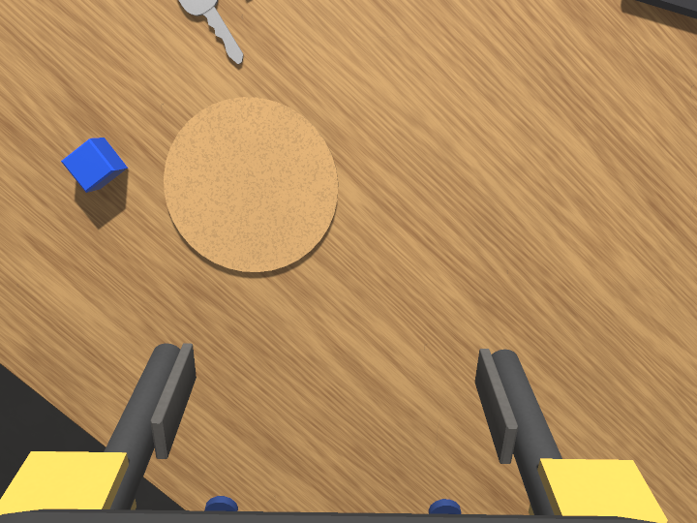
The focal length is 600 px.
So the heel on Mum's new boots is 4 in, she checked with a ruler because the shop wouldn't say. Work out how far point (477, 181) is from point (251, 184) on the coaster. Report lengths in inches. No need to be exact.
5 in
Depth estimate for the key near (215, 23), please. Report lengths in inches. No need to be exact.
13 in
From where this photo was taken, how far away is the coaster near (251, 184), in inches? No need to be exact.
14 in
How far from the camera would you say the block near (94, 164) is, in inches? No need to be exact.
13 in
